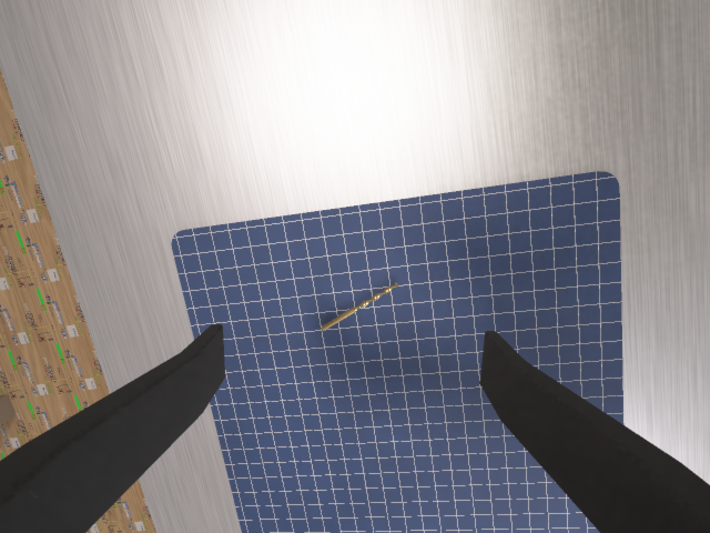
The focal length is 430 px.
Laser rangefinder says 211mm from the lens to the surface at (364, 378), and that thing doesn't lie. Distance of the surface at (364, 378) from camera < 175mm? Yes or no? No
